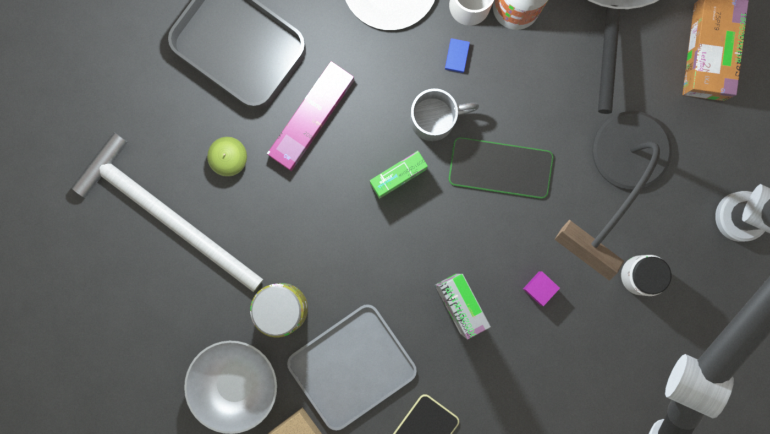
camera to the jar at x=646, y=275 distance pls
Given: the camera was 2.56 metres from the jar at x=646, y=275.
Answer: 2.56 metres
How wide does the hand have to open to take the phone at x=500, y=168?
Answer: 0.1 metres
